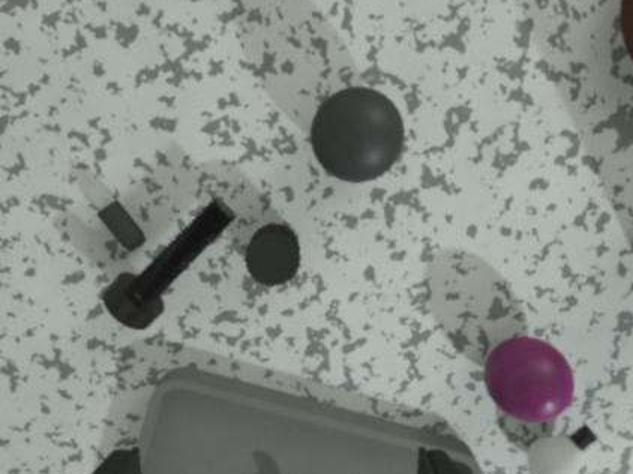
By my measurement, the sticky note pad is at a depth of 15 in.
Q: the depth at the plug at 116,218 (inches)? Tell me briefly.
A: Looks like 12.3 in.
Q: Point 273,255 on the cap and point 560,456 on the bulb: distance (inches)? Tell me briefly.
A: 10 in
